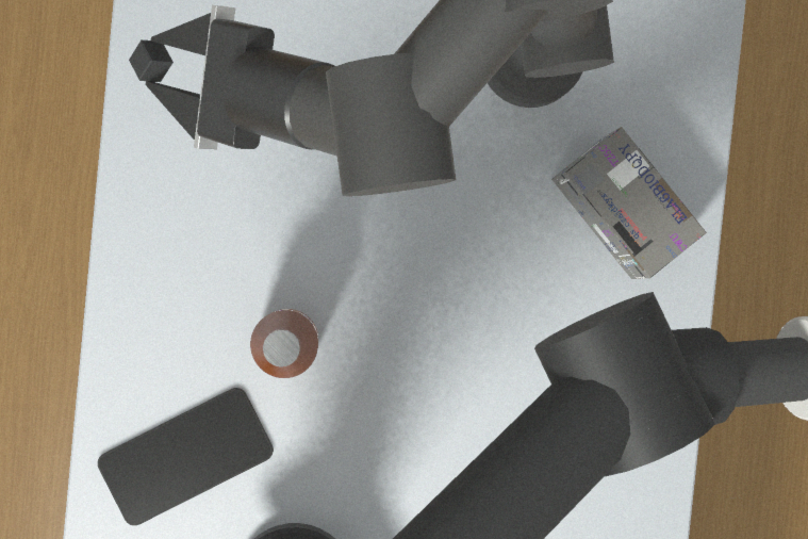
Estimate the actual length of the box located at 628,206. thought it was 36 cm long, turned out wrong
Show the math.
Distance from the camera ≈ 133.2 cm
Opposite edges: (586, 152), (672, 260)
Size in pixels = √((672 − 586)² + (260 − 152)²) = 138 px
Focal length ≈ 1450 px
Actual size = distance from the camera × size in pixels / focal length = 133.2 × 138 / 1450 = 12.7 cm
